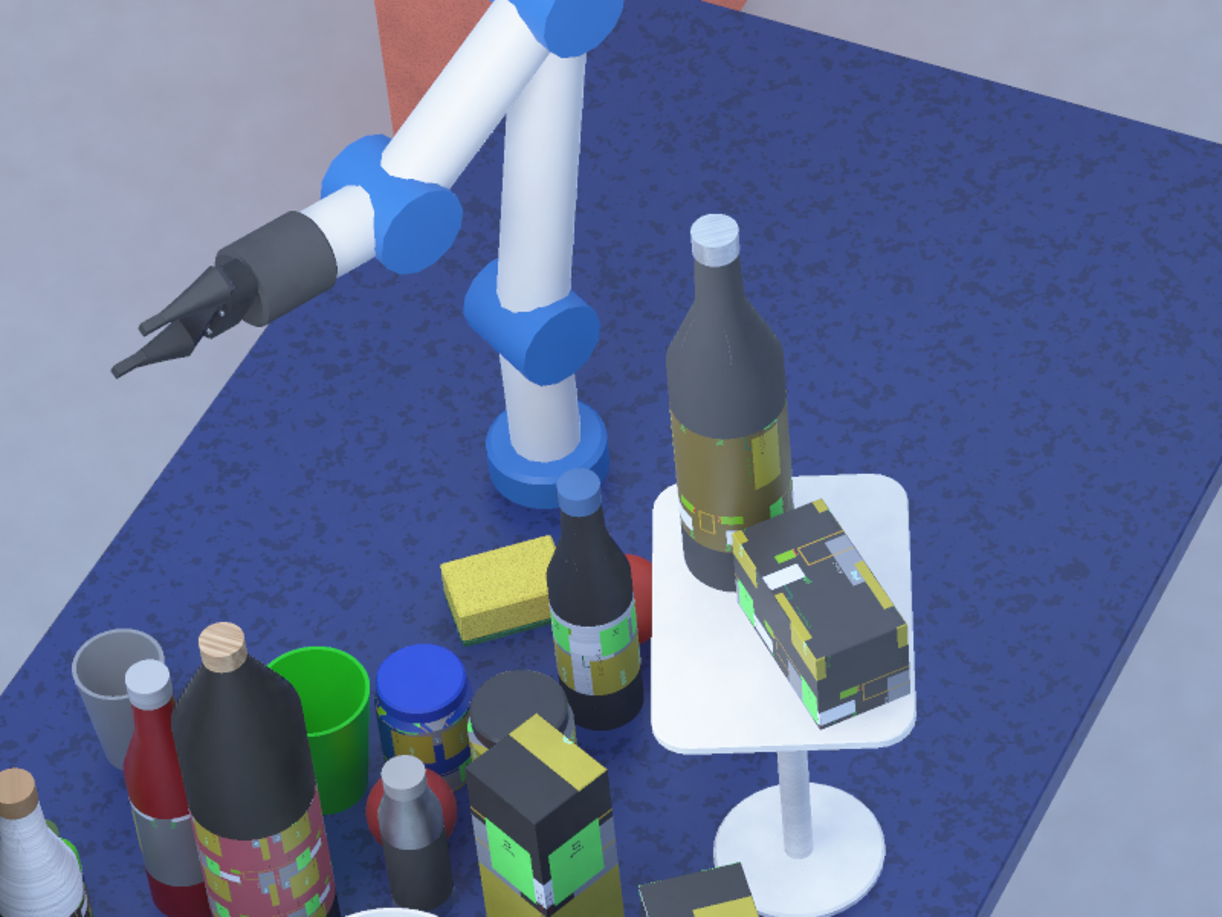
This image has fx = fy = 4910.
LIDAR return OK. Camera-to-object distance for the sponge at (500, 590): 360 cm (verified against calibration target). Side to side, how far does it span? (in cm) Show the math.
Depth = 360.0 cm (given)
Edges: (449, 606), (545, 580)
Apparent size = √((545 − 449)² + (606 − 580)²) = 99 px
True size = depth × apparent size / focal length = 360.0 × 99 / 4910 = 7.3 cm
